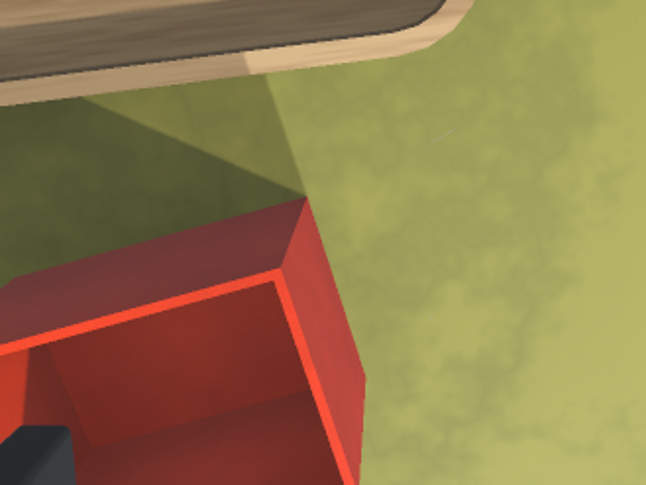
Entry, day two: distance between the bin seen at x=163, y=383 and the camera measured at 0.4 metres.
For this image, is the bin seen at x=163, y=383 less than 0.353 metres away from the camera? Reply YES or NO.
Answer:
NO.
